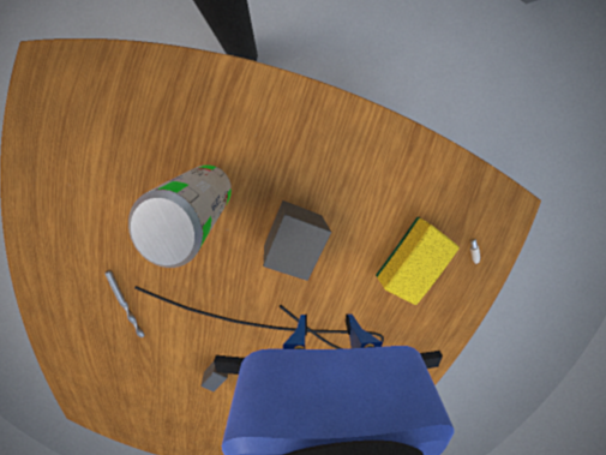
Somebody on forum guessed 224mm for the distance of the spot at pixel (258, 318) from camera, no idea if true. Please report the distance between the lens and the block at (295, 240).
251mm
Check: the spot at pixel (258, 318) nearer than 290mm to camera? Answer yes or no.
No
